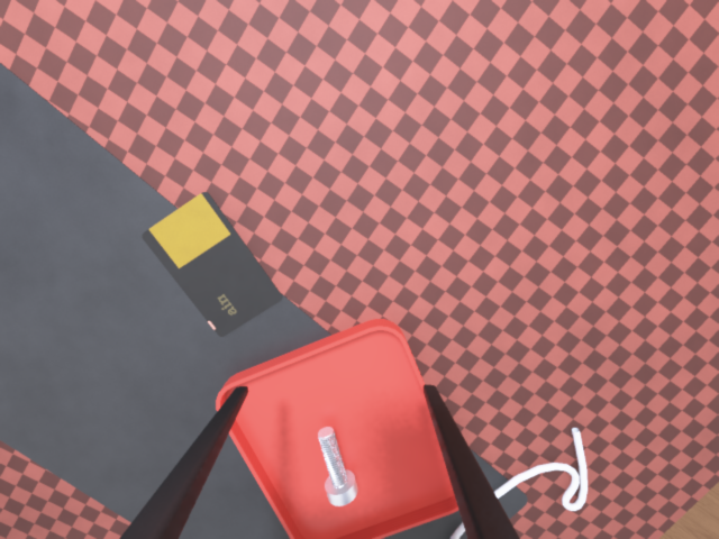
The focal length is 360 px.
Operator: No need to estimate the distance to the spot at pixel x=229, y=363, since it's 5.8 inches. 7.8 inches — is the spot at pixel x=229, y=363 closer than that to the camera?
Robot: yes
